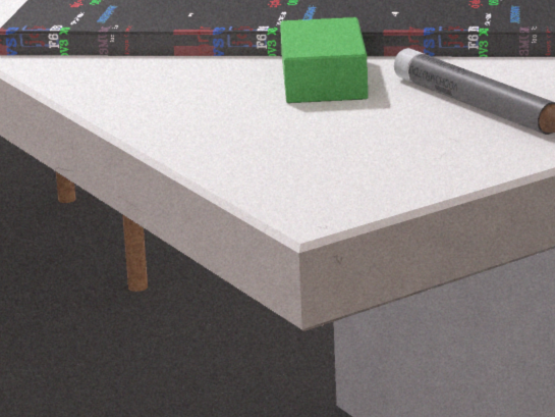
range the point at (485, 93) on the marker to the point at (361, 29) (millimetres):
93
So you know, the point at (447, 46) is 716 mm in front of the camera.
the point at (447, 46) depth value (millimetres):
716
